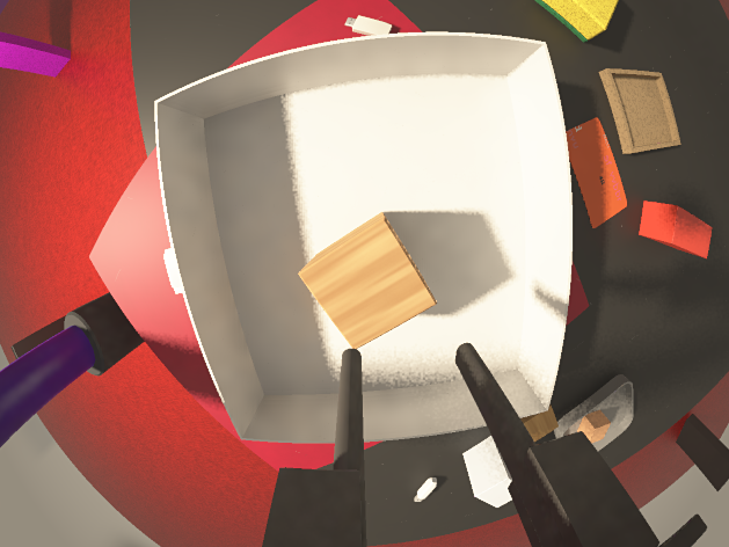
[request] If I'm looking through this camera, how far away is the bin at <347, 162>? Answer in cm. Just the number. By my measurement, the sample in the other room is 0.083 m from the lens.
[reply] 19.2
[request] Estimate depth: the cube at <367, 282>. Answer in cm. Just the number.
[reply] 15.6
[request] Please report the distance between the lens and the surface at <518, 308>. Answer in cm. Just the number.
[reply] 21.6
